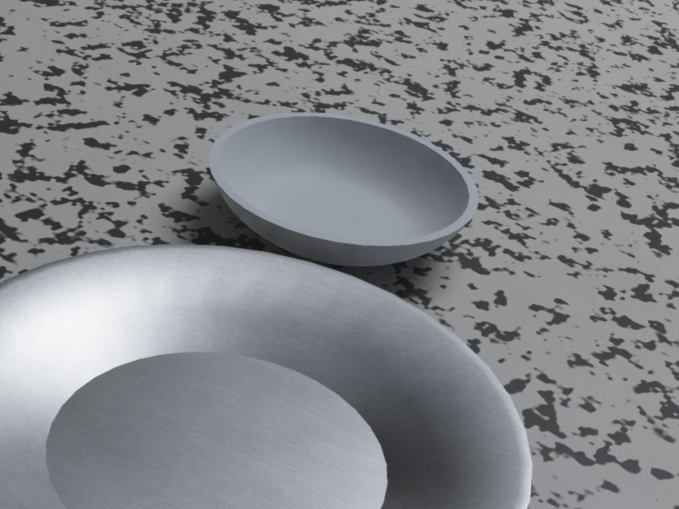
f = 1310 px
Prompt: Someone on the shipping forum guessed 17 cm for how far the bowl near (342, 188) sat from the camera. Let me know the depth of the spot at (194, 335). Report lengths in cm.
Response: 35.1

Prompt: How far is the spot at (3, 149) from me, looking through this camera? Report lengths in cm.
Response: 43.4

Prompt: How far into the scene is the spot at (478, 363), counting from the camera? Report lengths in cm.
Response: 34.2

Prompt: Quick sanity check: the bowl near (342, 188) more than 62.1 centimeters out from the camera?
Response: No.

